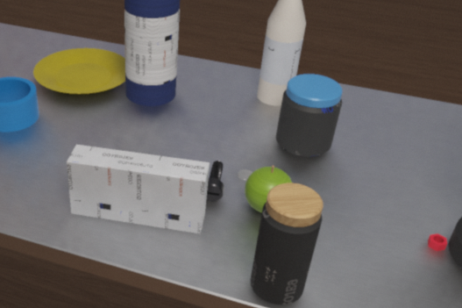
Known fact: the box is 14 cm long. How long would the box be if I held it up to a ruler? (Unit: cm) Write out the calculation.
Actual span ~ 14.0 cm, as given
There's nothing to calculate: the length is 14.0 cm.
